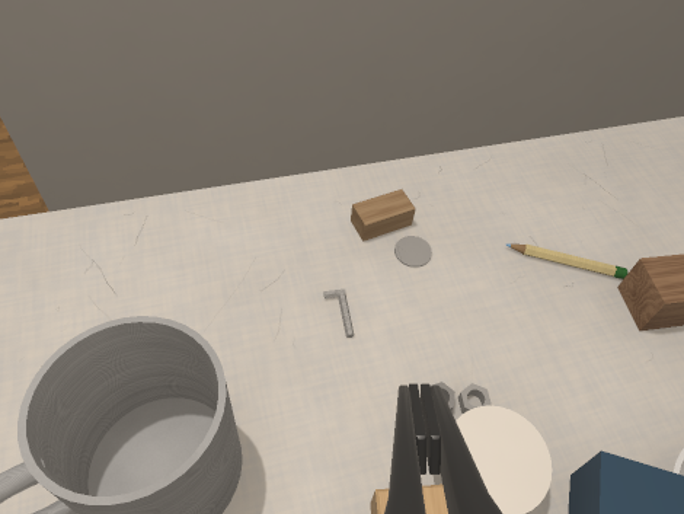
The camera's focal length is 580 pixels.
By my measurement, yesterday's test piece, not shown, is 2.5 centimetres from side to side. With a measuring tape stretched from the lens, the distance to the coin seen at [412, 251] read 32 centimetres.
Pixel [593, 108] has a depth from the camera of 71 centimetres.
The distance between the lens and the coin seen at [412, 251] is 32 centimetres.
